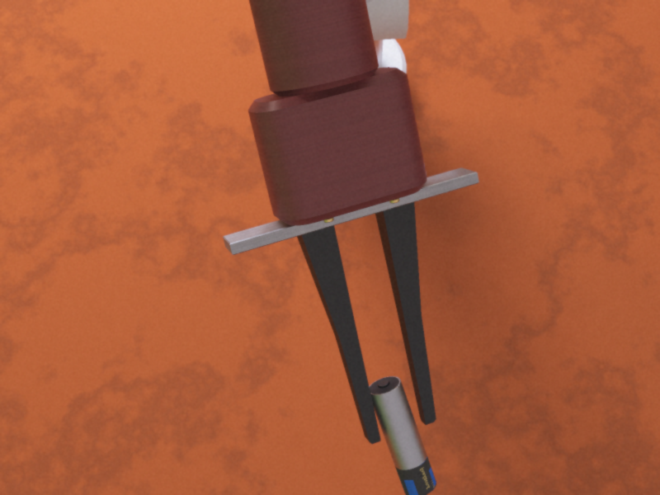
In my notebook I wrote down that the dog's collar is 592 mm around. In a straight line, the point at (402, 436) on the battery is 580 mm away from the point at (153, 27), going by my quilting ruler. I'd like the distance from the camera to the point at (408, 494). around 485 mm
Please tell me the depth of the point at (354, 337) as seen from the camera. around 456 mm
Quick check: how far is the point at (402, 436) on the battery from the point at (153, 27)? 580 mm
